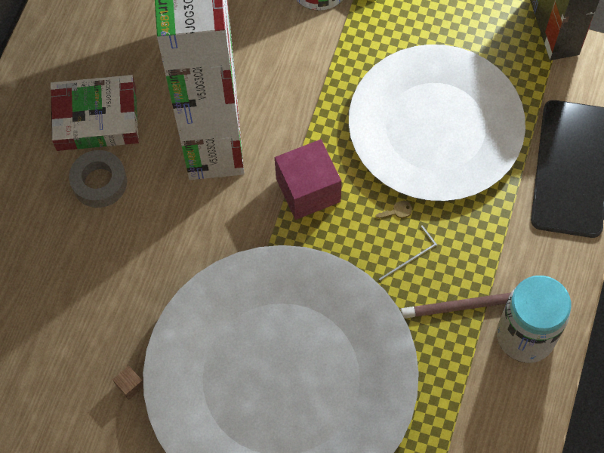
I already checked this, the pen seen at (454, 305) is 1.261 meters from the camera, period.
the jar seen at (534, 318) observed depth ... 1.162 meters
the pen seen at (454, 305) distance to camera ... 1.261 meters
